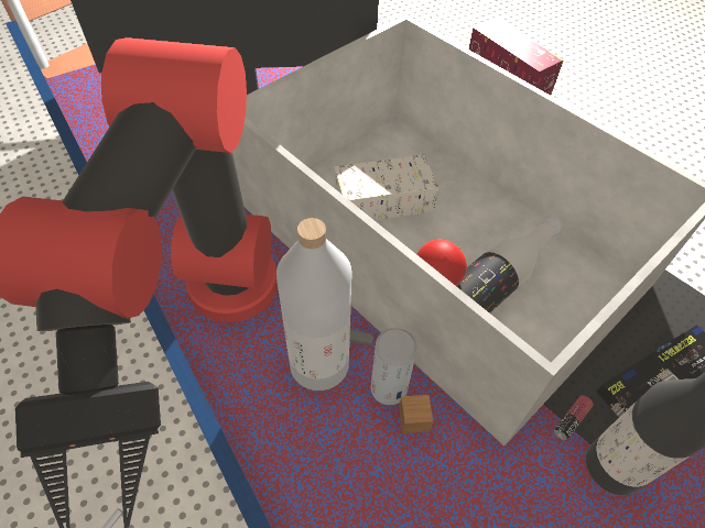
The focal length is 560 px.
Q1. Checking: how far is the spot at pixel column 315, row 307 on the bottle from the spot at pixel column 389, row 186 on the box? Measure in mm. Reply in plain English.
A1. I get 398 mm.

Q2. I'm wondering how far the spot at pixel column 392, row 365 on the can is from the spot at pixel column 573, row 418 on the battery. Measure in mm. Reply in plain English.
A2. I'd say 278 mm.

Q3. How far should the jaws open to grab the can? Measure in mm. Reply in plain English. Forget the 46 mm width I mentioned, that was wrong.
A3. Something like 49 mm.

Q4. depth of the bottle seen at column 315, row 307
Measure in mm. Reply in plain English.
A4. Looks like 635 mm.

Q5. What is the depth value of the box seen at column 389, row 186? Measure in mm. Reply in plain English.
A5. The depth is 972 mm.

